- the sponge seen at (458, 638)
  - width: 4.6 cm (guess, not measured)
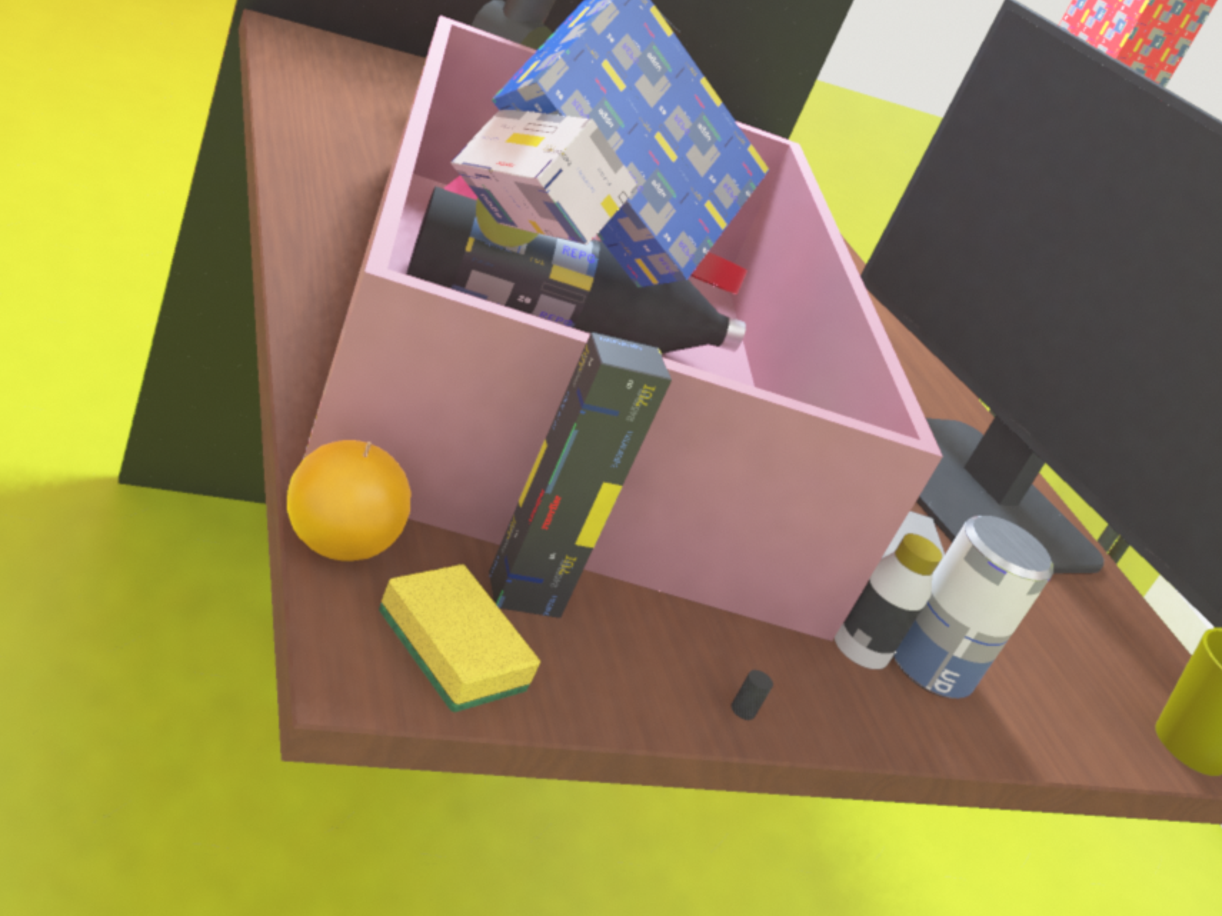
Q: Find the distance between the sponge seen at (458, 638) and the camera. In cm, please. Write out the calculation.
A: Real span ≈ 6.1 cm
Endpoints: (417, 664), (496, 607)
Span in the image = sqrt((496 - 417)^2 + (664 - 607)^2) = 97 px
Focal length ≈ 1330 px
Depth = focal length * real span / span in the image = 1330 * 6.1 / 97 = 83.6 cm
